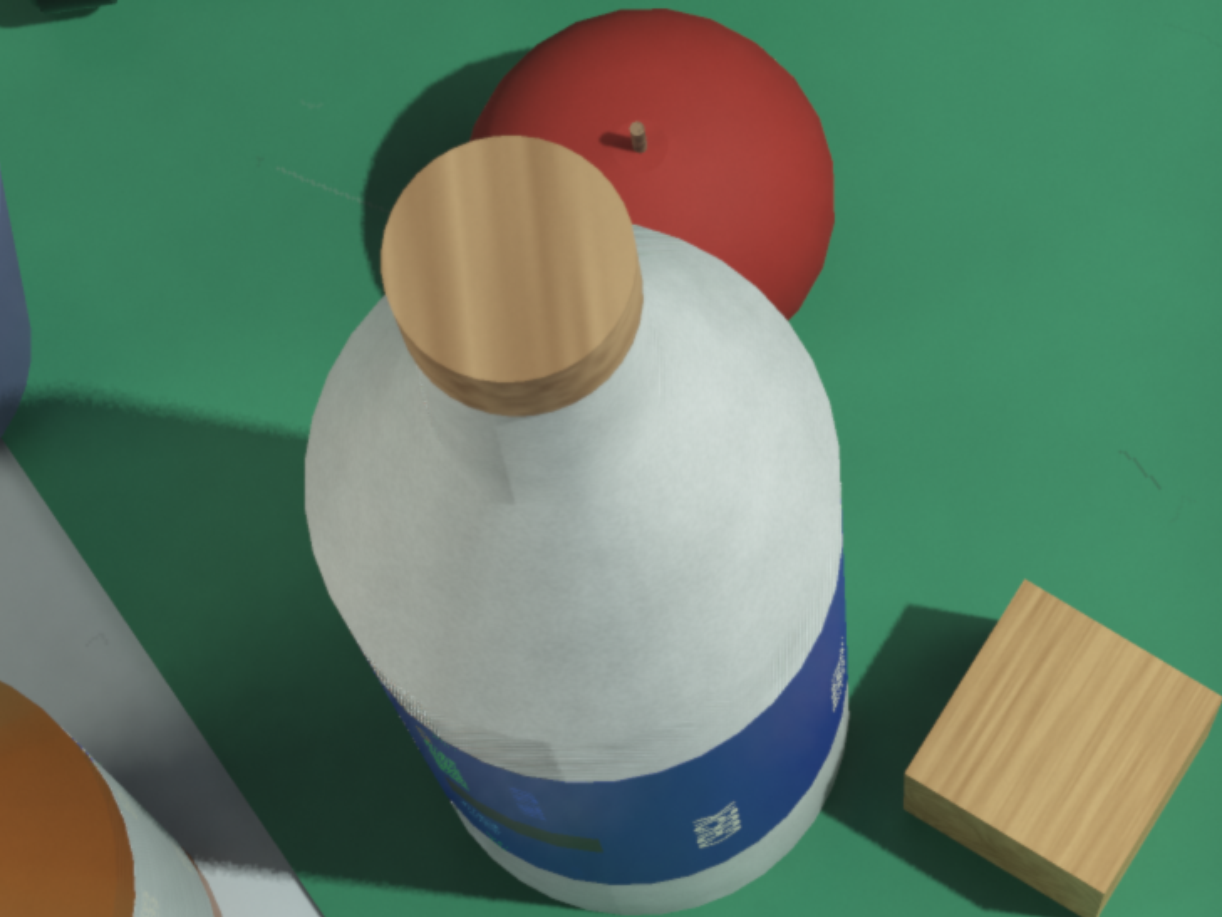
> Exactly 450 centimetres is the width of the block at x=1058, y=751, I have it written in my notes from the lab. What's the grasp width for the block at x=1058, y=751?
It looks closer to 4.1 centimetres, so I'd double-check that 450 centimetres.
